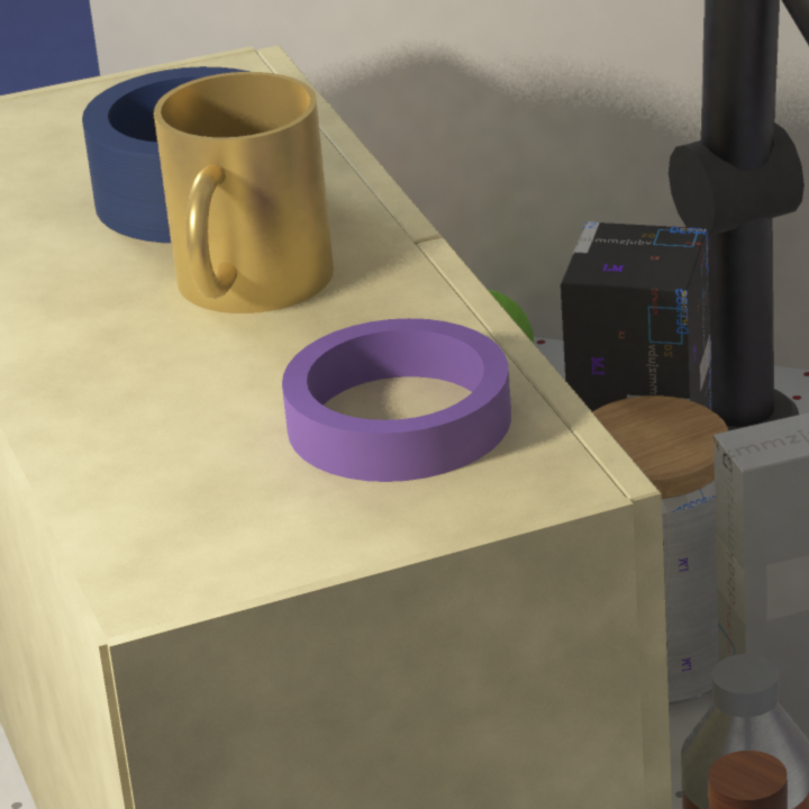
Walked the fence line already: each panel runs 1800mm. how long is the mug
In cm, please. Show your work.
Distance ≈ 131.8 cm
Edge pixels: (231, 73), (260, 311)
Span in the image = √((260 - 231)² + (311 - 73)²) = 240 px
Focal length ≈ 2830 px
Physical span = distance · span in the image / focal length = 131.8 · 240 / 2830 = 11.2 cm
